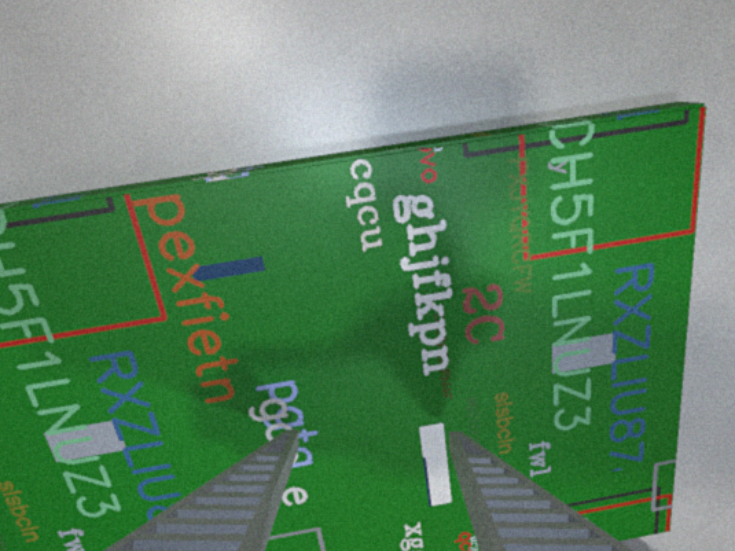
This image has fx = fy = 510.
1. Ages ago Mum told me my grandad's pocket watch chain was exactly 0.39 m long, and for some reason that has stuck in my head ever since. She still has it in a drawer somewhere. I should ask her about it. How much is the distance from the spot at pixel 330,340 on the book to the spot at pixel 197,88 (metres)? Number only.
0.084
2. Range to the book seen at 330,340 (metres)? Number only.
0.162
